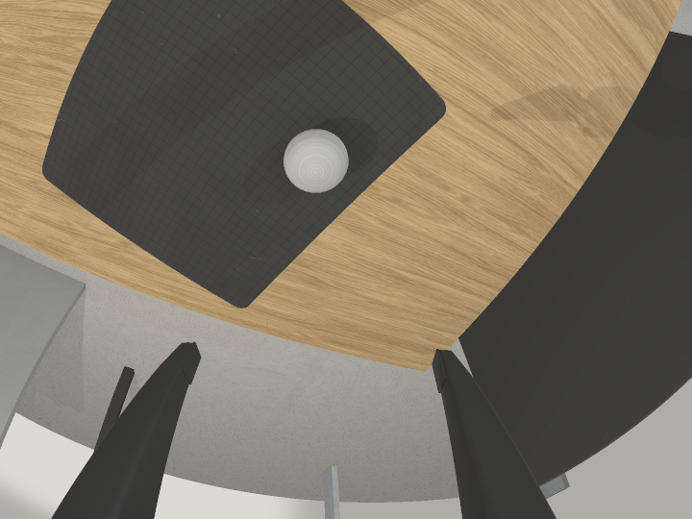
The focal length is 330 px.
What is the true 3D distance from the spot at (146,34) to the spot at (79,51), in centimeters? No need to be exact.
The spot at (146,34) and the spot at (79,51) are 10 centimeters apart.
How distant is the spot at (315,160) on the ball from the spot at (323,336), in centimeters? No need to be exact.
The vector from the spot at (315,160) on the ball to the spot at (323,336) has a length of 32 centimeters.
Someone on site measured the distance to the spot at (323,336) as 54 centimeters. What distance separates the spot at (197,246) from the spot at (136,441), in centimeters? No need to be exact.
As the crow flies, the spot at (197,246) to the spot at (136,441) is 37 centimeters.
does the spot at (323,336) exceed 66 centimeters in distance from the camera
No
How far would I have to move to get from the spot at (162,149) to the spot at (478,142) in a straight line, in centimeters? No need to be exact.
Taking depth into account, the spot at (162,149) and the spot at (478,142) are 37 centimeters apart.
